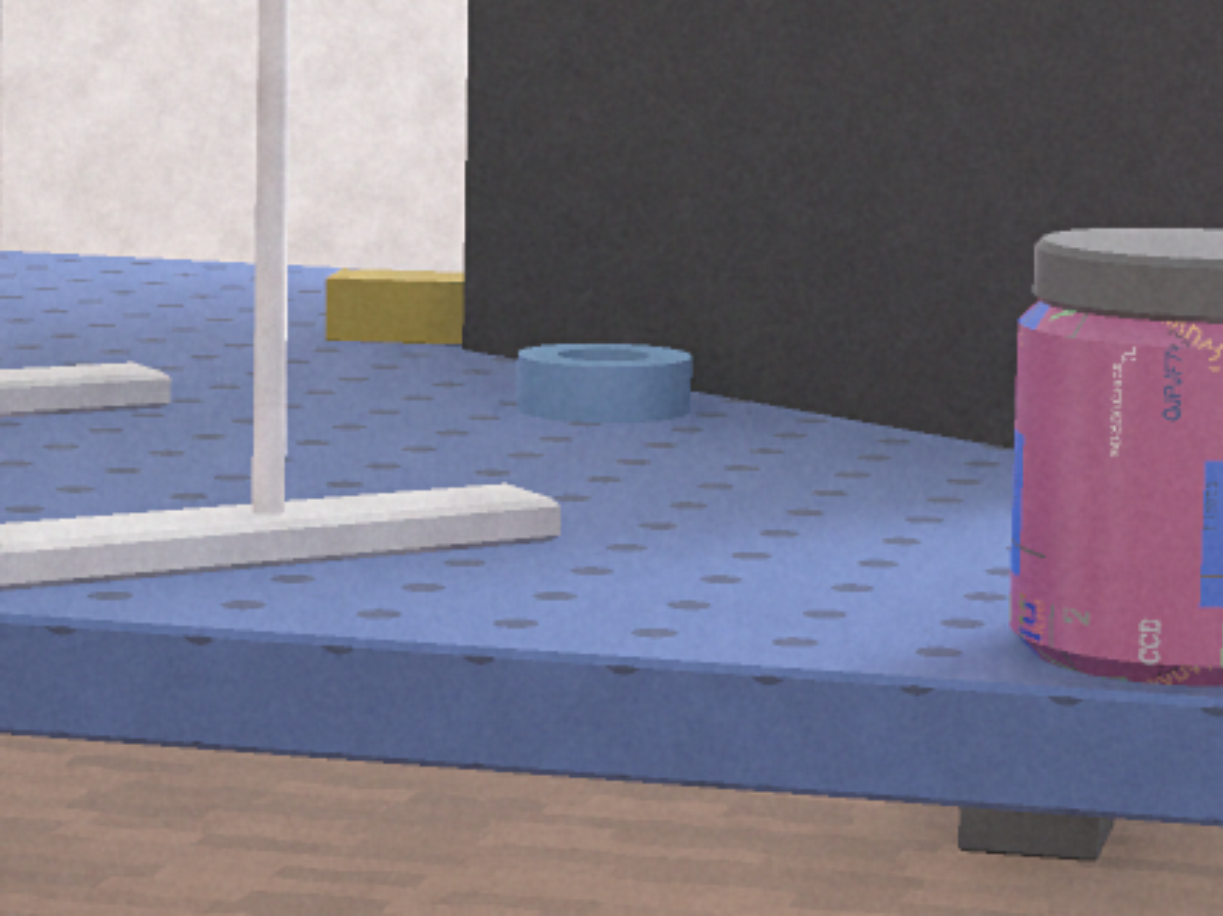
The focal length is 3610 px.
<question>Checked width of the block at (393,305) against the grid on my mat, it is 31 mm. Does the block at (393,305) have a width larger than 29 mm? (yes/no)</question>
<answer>yes</answer>
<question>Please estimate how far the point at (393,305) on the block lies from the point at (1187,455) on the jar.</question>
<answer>I get 710 mm.</answer>
